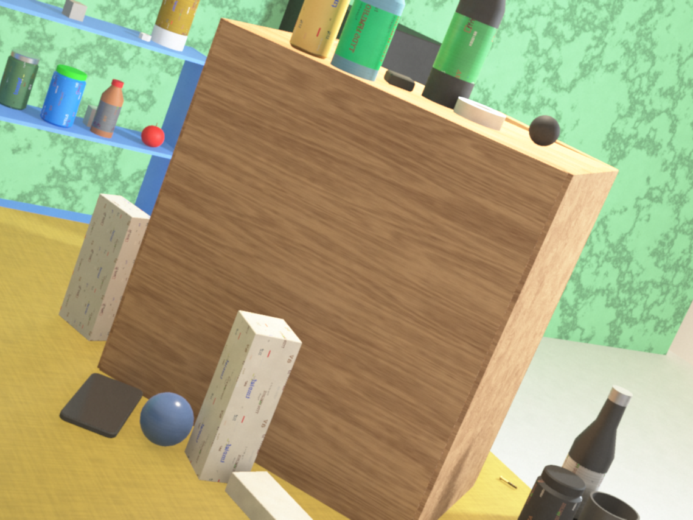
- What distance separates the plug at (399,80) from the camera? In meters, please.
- ~1.46 m.
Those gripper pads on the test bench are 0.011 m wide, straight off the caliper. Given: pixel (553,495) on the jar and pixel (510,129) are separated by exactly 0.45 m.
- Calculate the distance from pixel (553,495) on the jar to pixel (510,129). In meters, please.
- 0.45 m.
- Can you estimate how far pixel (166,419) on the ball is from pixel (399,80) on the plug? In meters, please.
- ~0.47 m.
